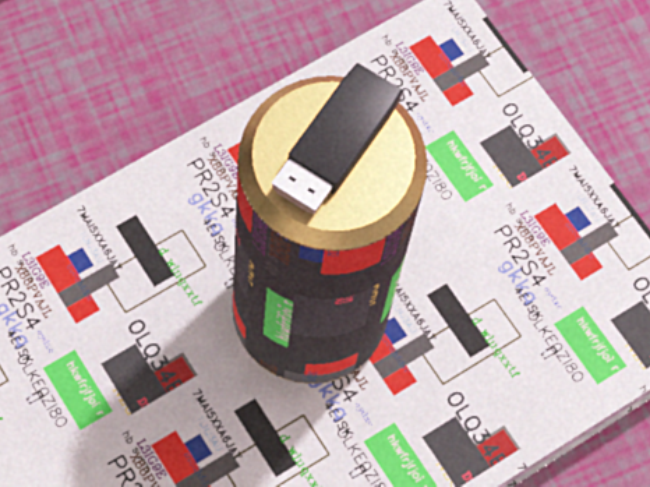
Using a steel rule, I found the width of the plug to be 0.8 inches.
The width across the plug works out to 0.8 inches.
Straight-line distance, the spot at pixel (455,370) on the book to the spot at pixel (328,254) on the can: 6.4 inches.
